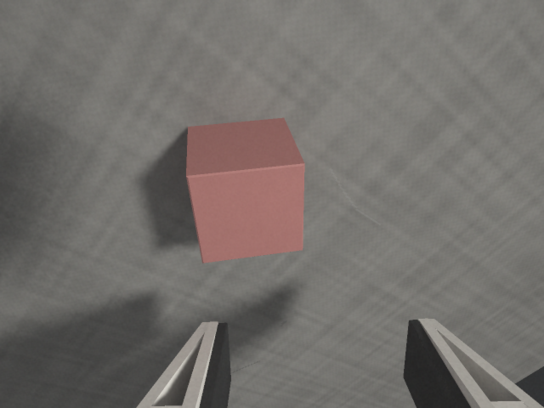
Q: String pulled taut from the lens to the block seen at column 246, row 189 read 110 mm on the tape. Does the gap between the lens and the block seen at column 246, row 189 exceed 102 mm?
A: Yes.
